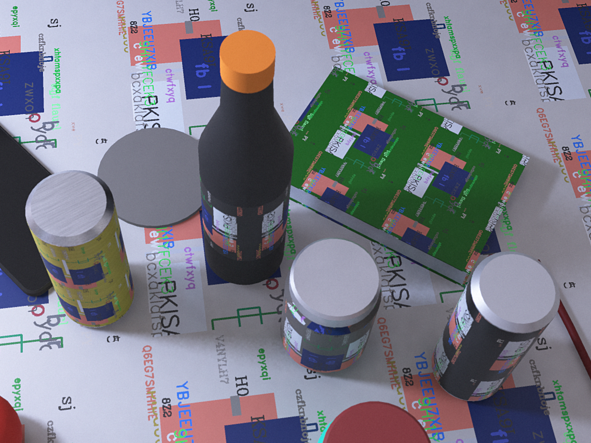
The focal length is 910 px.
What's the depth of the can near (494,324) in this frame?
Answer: around 21 inches
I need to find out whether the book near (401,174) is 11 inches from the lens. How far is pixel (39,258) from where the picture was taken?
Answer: around 26 inches
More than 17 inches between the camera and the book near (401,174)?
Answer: yes
